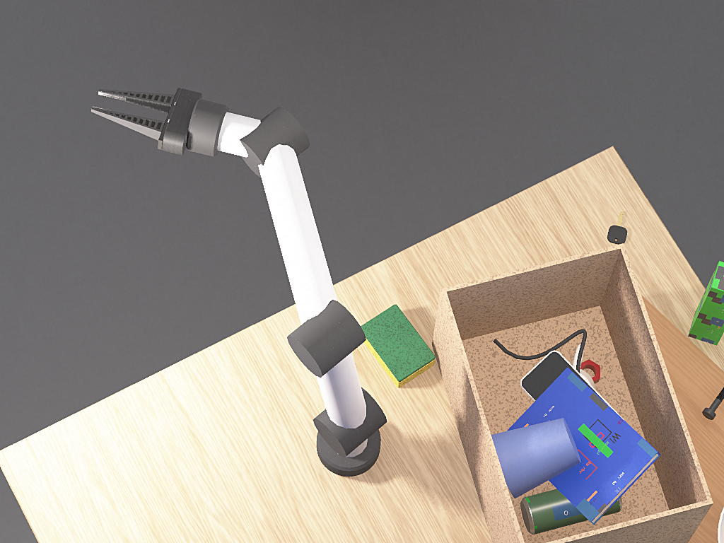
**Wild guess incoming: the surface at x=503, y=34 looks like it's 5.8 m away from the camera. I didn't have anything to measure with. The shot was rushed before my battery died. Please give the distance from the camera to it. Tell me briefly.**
4.29 m from the camera.

